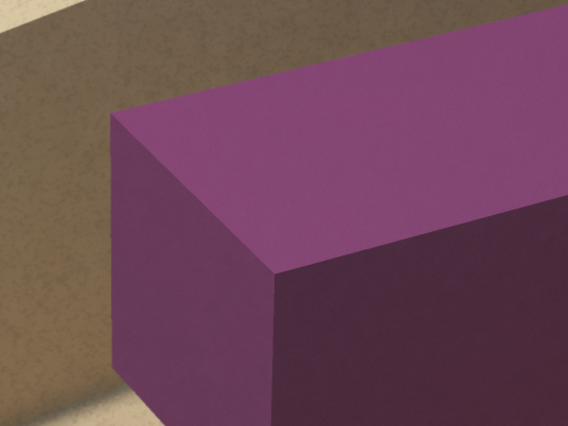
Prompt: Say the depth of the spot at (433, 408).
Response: 400 millimetres.

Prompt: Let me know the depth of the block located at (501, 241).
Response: 392 millimetres.

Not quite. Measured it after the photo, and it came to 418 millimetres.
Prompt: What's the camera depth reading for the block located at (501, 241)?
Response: 418 millimetres.

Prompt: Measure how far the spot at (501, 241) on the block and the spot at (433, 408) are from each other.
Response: 25 millimetres.

